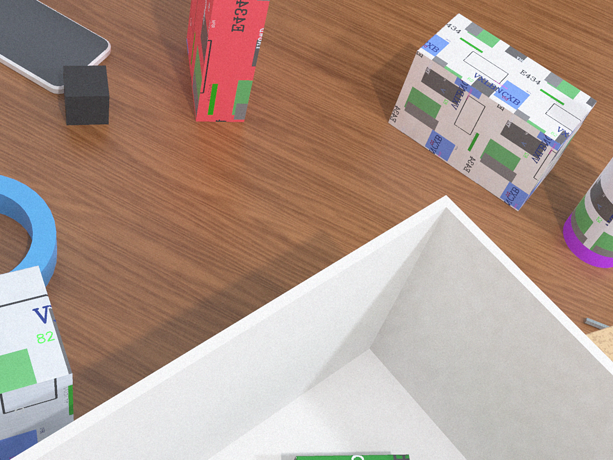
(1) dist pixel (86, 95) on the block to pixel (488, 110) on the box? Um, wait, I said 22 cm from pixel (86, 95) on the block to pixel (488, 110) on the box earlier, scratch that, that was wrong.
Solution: about 30.6 cm
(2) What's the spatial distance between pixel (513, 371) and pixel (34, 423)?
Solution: about 26.3 cm
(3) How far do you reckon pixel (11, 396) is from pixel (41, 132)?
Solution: about 32.4 cm
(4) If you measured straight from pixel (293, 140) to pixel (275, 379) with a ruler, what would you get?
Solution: about 26 cm
